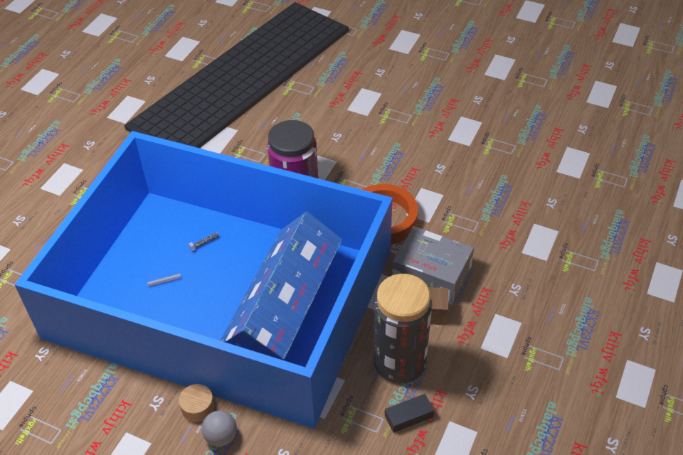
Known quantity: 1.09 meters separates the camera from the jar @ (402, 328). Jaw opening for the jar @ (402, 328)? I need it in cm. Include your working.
Depth ≈ 109.0 cm (from the question)
Edges: (374, 327), (429, 329)
Size in pixels = √((429 − 374)² + (329 − 327)²) = 55 px
Focal length ≈ 900 px
Real size = depth × size in pixels ÷ focal length = 109.0 × 55 ÷ 900 = 6.7 cm
